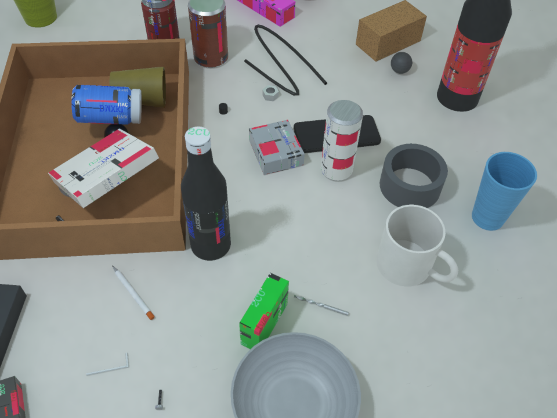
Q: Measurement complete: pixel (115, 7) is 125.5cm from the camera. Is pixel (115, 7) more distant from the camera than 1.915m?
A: No.
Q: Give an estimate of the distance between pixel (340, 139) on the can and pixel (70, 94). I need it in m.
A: 0.512
